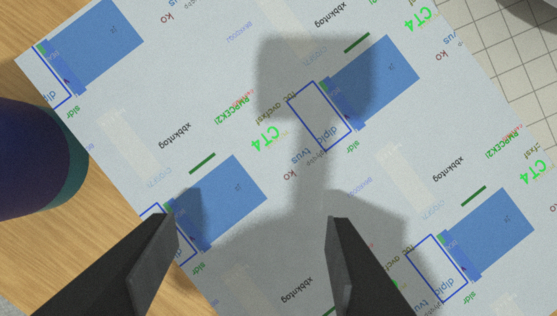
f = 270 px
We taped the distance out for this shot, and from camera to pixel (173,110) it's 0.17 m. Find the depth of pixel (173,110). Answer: 0.17 m
